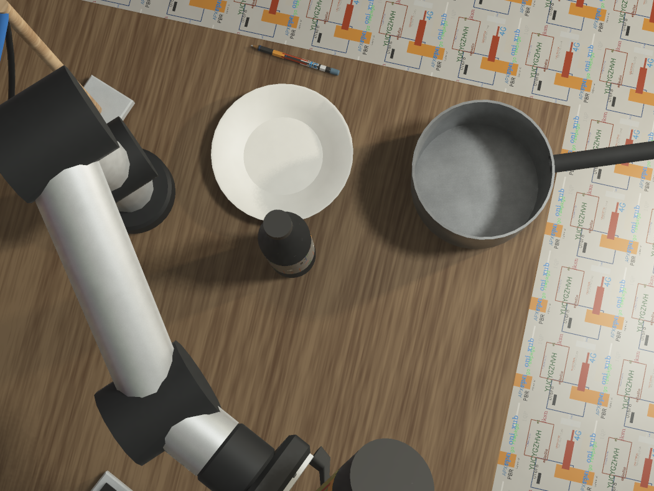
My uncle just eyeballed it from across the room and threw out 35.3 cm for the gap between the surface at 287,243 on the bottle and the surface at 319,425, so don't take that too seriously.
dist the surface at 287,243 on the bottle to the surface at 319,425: 27.1 cm
